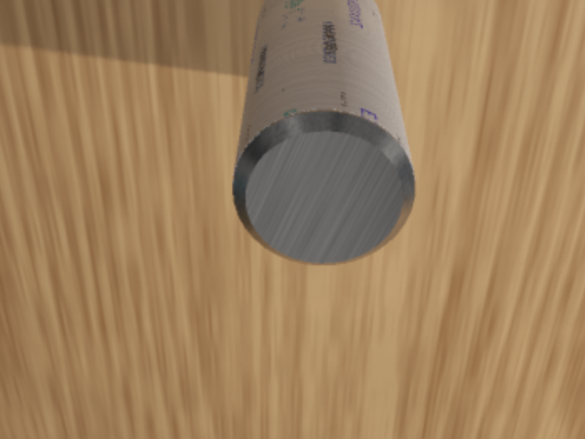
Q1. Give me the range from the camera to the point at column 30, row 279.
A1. approx. 16.2 inches

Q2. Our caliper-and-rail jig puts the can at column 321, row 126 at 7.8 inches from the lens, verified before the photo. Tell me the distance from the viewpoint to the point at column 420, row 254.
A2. approx. 14.9 inches

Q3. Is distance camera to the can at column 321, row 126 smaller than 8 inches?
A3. yes

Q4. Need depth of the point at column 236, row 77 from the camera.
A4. approx. 12.9 inches

